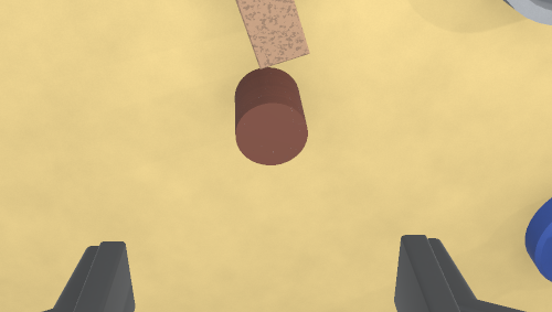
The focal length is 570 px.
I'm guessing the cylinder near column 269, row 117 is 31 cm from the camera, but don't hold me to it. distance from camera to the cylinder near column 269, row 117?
31.6 cm

